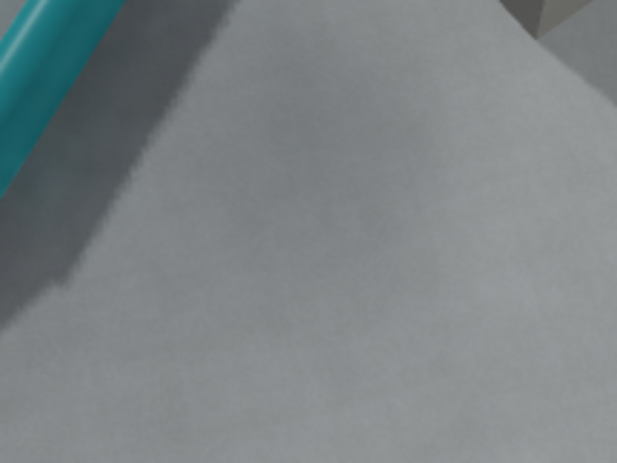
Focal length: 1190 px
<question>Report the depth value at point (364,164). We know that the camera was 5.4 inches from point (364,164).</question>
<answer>5.4 inches</answer>
